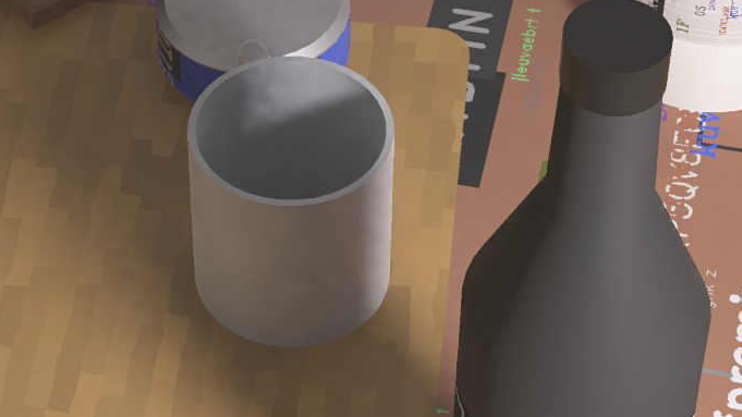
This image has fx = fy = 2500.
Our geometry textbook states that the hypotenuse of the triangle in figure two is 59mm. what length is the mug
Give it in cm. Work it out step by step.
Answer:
Depth ≈ 99.0 cm
Opposite edges: (283, 346), (293, 57)
Size in the image = √((293 - 283)² + (346 - 57)²) = 289 px
Actual size = depth × size in the image / focal length = 99.0 × 289 / 2500 = 11.4 cm
